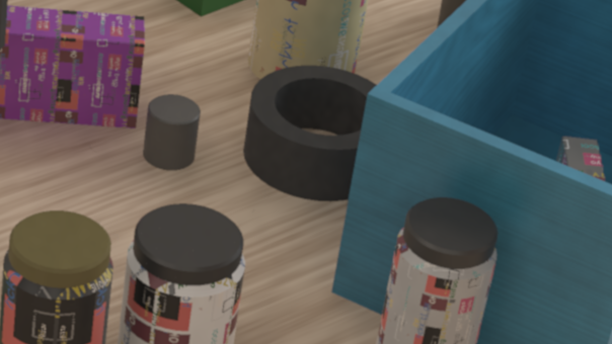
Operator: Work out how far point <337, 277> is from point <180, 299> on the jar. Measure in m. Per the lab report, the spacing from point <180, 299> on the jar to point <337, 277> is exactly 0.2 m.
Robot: 0.2
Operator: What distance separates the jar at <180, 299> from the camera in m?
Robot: 1.4
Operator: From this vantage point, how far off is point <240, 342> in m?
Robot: 1.5
